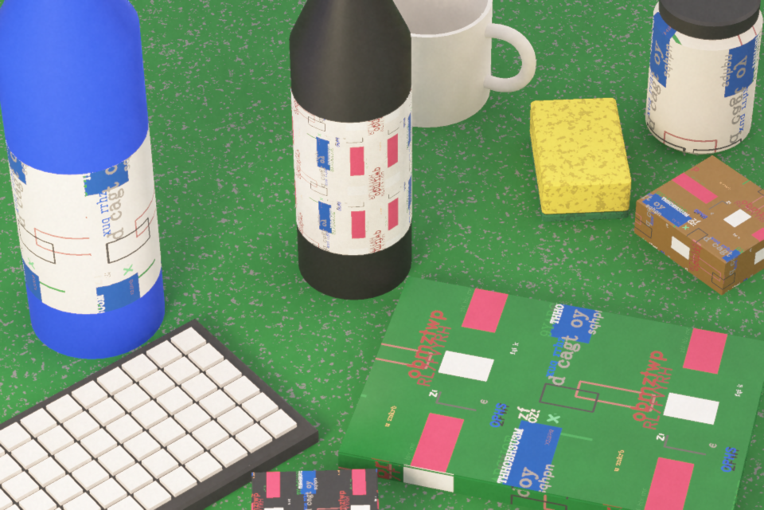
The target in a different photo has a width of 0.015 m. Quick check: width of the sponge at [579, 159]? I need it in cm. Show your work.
Distance ≈ 173.4 cm
Endpoints: (533, 161), (626, 157)
Size in the image = √((626 − 533)² + (161 − 157)²) = 93 px
Focal length ≈ 2550 px
True size = distance × size in the image ÷ focal length = 173.4 × 93 ÷ 2550 = 6.3 cm
